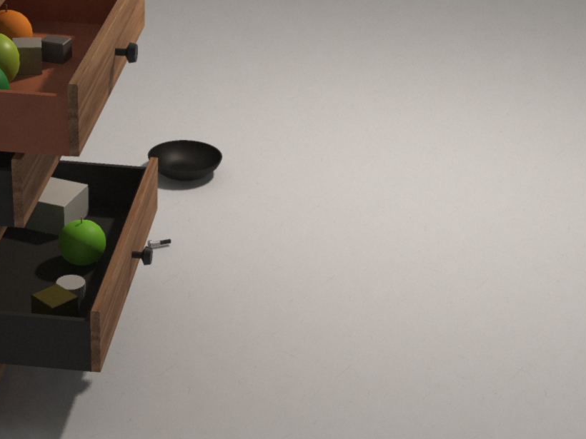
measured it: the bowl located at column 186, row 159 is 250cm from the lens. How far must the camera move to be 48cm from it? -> 202cm
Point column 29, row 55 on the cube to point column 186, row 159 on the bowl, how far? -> ~77cm
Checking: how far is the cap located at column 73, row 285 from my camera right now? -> ~184cm
